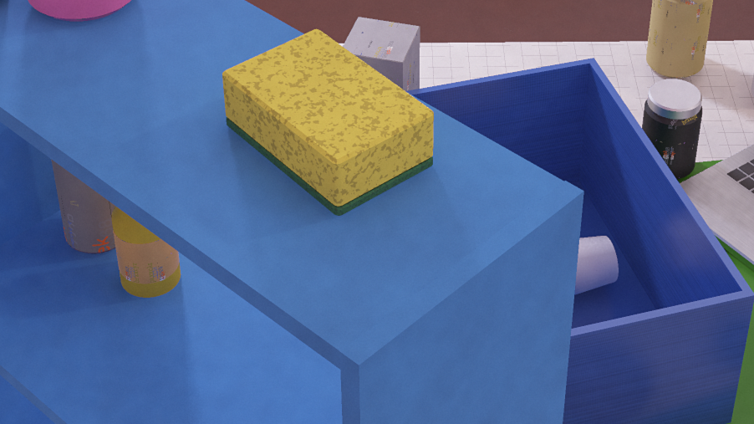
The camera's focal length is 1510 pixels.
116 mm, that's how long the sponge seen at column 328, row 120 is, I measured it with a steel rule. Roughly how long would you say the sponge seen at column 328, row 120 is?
116 mm
